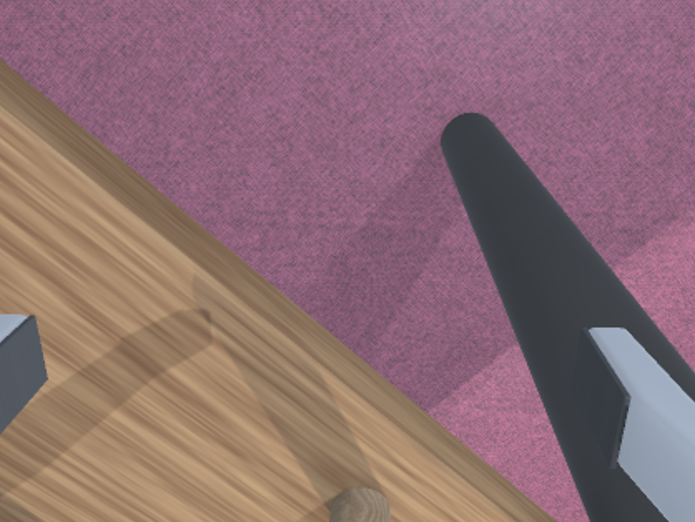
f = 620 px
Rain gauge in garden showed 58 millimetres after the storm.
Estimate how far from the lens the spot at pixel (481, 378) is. 1140 millimetres, roughly.
